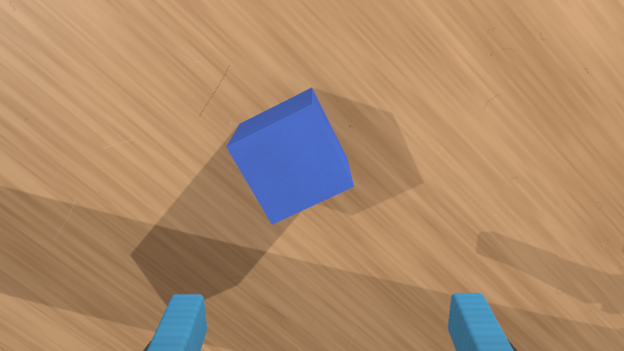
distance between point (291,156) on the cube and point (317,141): 12 mm
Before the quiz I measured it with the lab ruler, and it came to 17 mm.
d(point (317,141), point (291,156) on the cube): 17 mm
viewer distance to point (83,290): 362 mm
